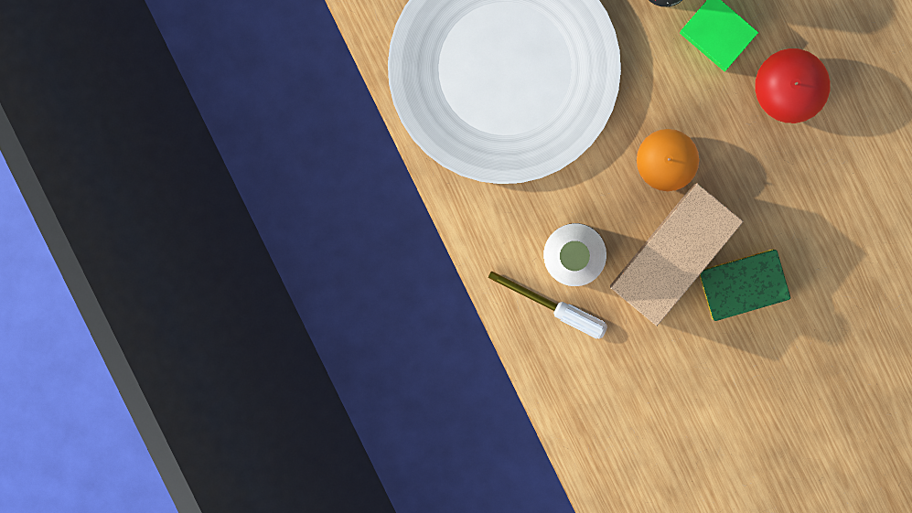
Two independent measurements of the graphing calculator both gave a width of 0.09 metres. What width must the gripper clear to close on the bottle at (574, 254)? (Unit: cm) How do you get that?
Distance from the camera ≈ 213.2 cm
Edges: (547, 268), (602, 241)
Size in the image = √((602 - 547)² + (268 - 241)²) = 61 px
Focal length ≈ 2120 px
Actual size = distance from the camera · size in the image / focal length = 213.2 · 61 / 2120 = 6.1 cm
